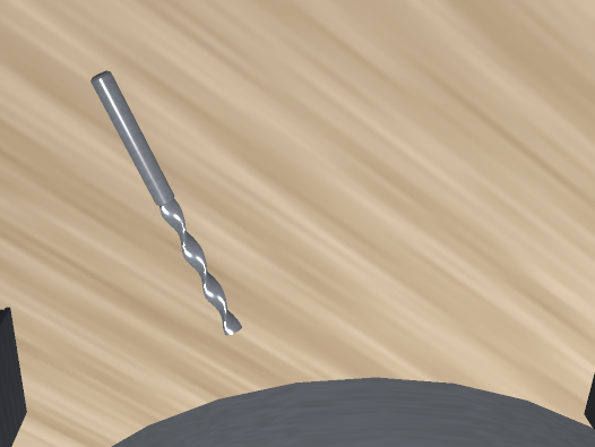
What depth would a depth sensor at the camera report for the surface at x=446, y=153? The depth is 17.2 cm.
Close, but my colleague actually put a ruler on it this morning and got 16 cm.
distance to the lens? It's 16 cm.
